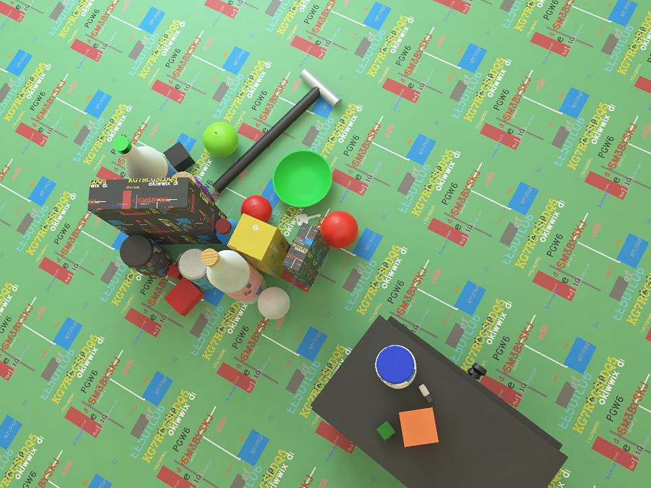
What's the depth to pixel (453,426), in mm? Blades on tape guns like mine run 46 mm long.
Close to 1194 mm.

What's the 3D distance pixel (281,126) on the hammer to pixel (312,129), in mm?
Around 70 mm.

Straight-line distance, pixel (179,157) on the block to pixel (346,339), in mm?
Approximately 537 mm.

